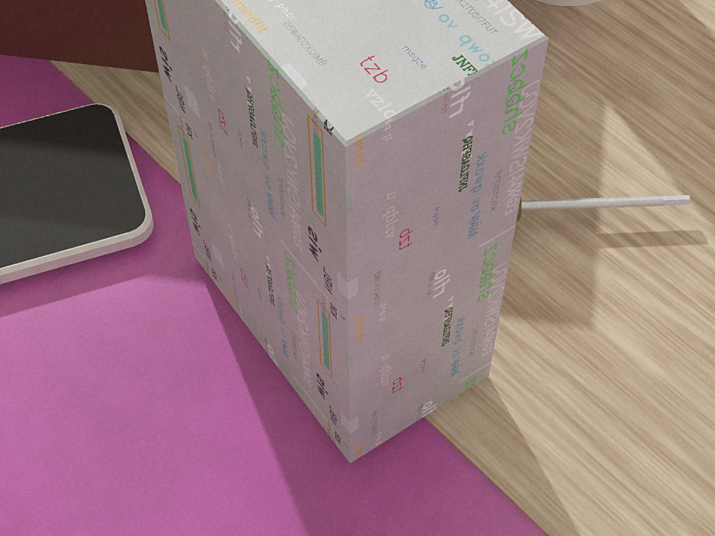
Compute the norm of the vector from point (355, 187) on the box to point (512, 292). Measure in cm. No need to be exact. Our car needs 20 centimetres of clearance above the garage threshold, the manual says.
17 centimetres.
